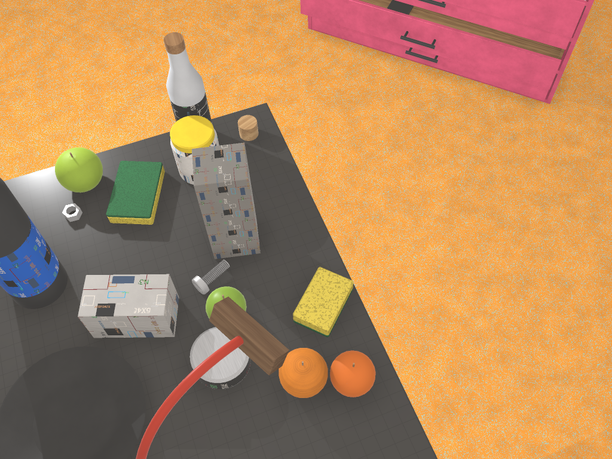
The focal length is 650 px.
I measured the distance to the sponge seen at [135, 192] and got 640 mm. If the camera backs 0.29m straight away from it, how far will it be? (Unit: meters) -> Going by the figure you gave, it's 0.93m.
